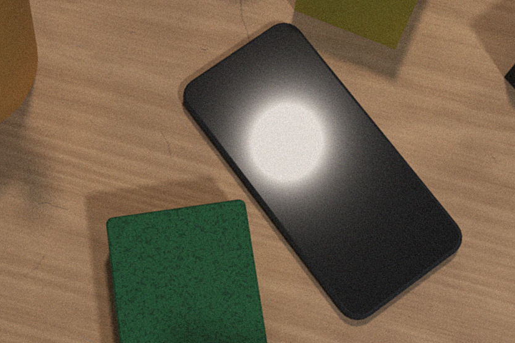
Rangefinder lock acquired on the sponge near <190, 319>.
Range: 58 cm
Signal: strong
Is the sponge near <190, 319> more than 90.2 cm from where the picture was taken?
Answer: no
